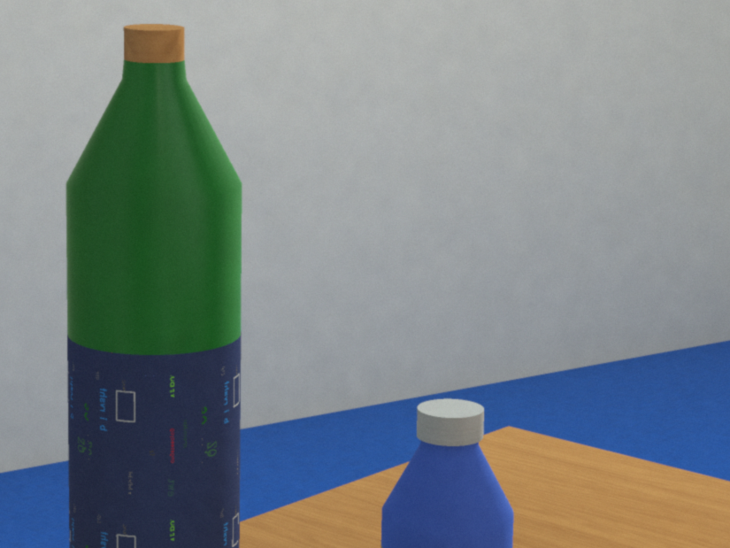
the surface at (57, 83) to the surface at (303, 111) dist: 574 millimeters
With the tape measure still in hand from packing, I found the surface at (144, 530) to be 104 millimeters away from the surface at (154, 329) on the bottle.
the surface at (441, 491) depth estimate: 953 millimeters
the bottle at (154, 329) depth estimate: 1058 millimeters
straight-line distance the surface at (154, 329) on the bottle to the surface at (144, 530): 104 millimeters
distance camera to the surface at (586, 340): 5074 millimeters
